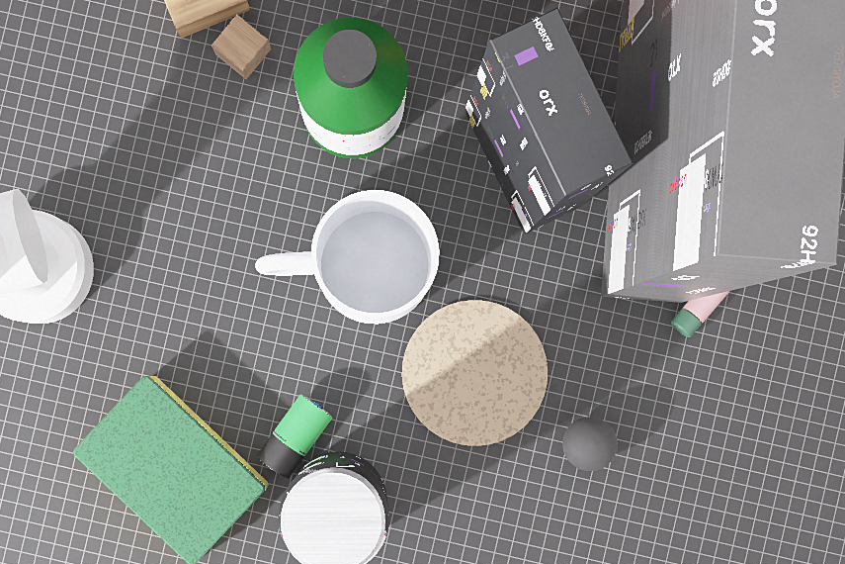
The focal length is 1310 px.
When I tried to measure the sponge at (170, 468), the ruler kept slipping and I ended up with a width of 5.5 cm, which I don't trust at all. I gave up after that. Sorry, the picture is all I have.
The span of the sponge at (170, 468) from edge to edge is 7.2 cm.
